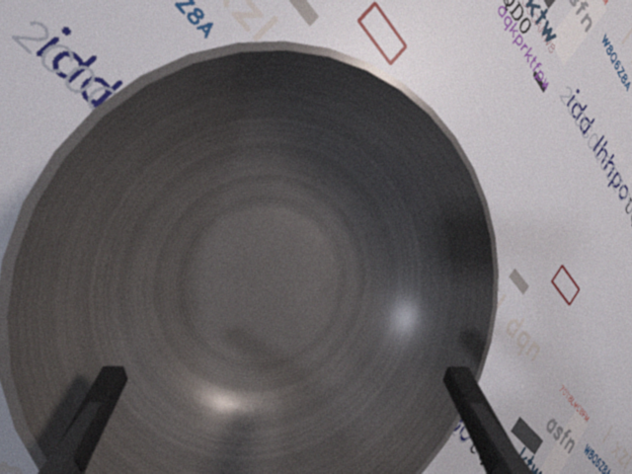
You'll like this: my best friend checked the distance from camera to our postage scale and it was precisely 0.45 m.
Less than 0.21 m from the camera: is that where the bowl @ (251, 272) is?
Yes
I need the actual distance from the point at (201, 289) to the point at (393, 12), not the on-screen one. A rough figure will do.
0.19 m
